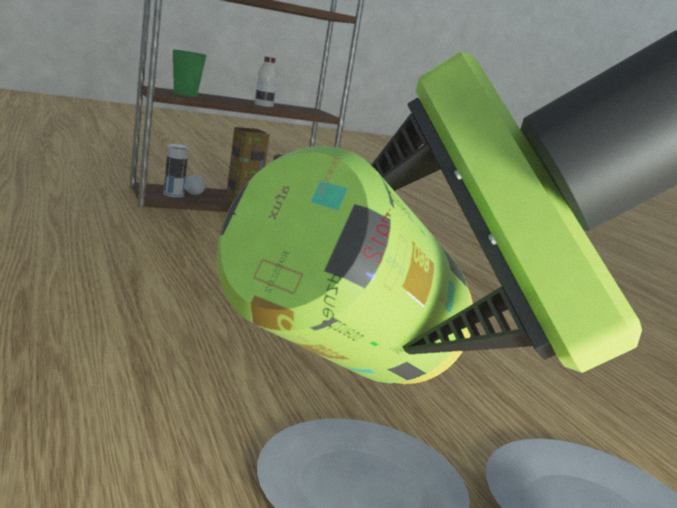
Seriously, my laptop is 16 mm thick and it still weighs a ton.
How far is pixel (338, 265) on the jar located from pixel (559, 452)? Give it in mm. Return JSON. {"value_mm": 749}
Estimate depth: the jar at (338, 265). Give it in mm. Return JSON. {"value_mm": 234}
